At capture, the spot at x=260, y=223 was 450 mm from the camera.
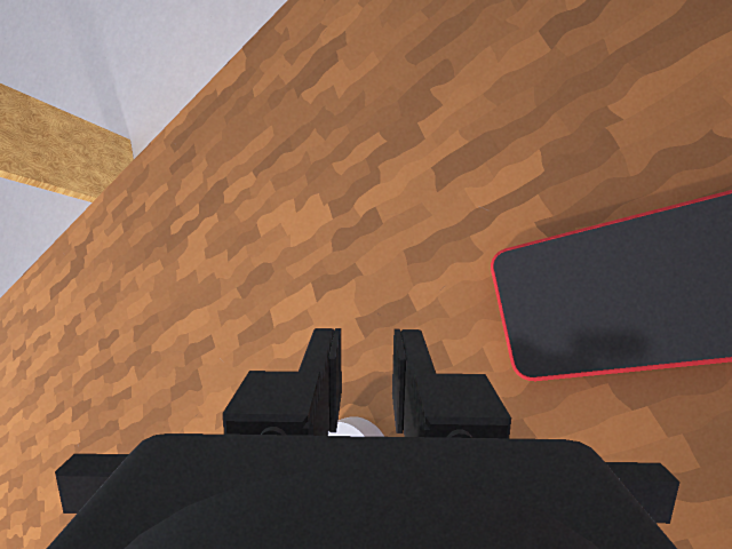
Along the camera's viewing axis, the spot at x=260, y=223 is 450 mm out.
